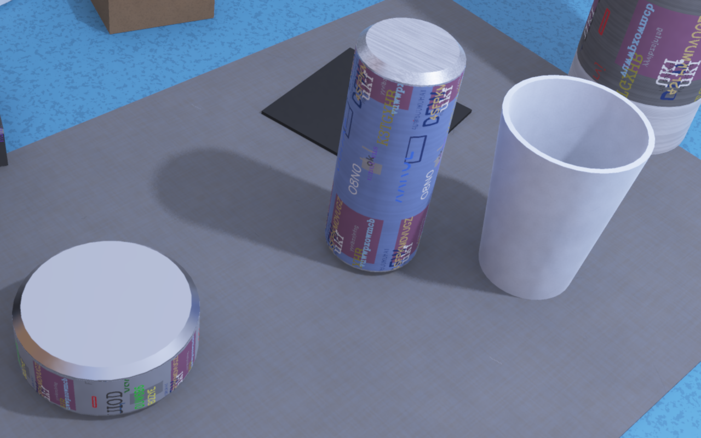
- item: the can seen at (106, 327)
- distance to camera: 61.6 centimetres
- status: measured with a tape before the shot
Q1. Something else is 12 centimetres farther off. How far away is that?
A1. That would be 73.6 centimetres.

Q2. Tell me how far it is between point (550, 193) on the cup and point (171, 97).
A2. A string stretched from point (550, 193) on the cup to point (171, 97) would measure 36.4 centimetres.

